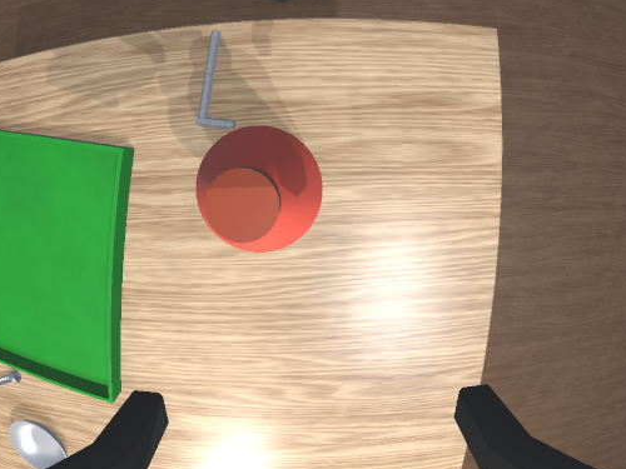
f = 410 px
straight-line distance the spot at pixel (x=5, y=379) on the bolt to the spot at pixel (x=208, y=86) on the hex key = 43 cm
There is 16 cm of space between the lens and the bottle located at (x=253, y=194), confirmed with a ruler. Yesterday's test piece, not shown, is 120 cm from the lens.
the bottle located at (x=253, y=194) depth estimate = 16 cm
